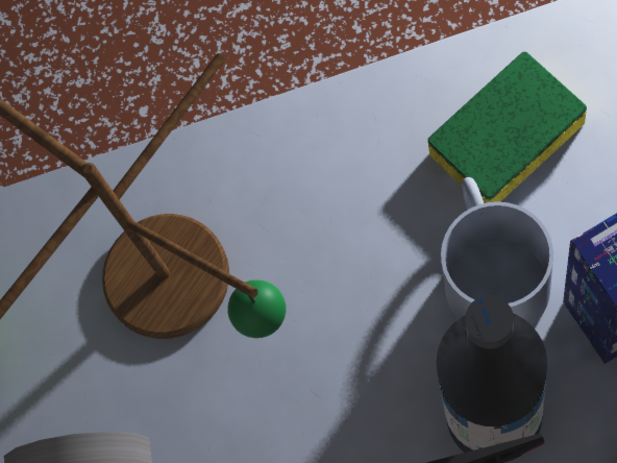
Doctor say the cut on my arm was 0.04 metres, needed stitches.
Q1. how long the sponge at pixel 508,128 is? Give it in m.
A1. 0.119 metres

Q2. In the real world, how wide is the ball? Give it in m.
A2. 0.041 metres

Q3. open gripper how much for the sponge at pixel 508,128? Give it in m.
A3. 0.078 metres

